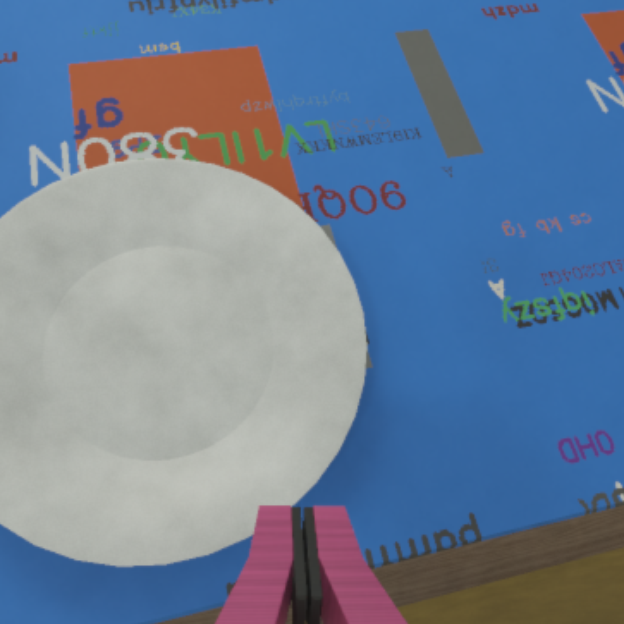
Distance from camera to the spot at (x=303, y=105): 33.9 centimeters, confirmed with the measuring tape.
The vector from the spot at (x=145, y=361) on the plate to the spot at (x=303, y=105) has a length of 20.8 centimeters.
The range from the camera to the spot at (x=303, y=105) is 33.9 centimeters.
